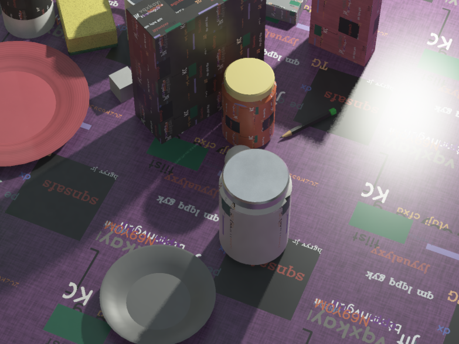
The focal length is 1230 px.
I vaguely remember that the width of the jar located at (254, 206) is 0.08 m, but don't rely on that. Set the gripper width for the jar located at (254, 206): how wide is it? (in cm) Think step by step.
Depth ≈ 149.6 cm
Edge pixels: (219, 206), (290, 206)
Span in the image = 290 - 219 = 71 px
Real span = depth · span in the image / focal length = 149.6 · 71 / 1230 = 8.6 cm
